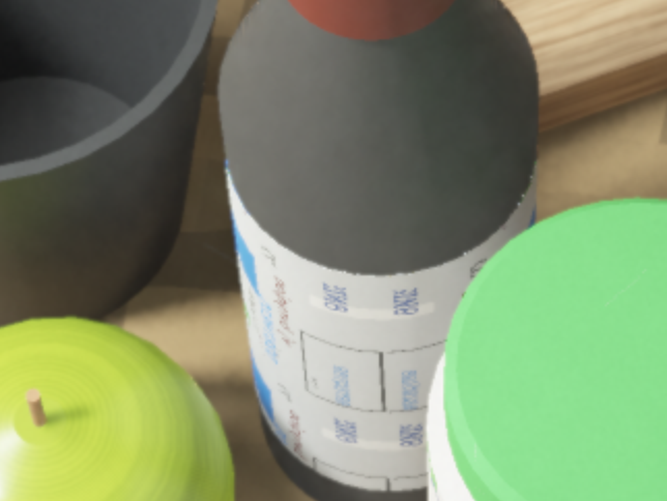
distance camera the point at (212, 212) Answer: Its depth is about 662mm.
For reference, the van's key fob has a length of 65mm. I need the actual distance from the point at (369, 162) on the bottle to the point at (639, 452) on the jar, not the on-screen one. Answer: I get 66mm.
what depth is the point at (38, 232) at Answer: The point at (38, 232) sits about 598mm away.
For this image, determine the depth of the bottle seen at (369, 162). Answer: Somewhere near 518mm.
